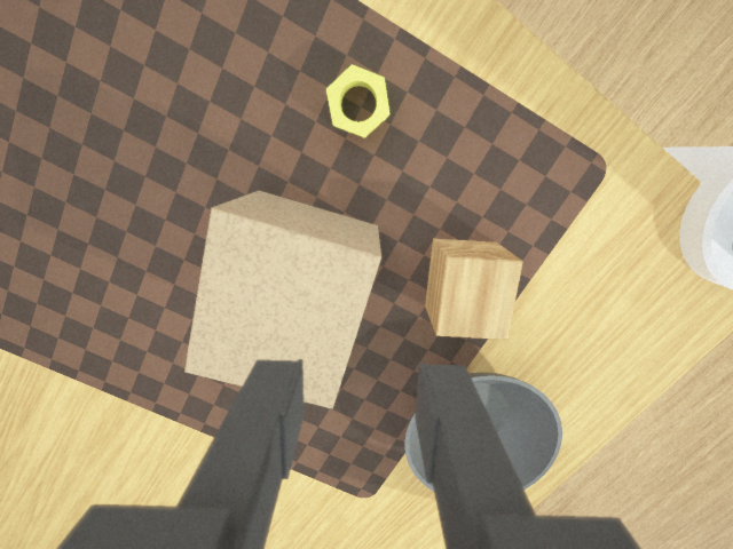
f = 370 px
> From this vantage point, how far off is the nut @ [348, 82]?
20.2cm
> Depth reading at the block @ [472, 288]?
20.8cm
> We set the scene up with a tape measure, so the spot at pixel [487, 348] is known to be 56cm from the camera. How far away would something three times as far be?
168cm
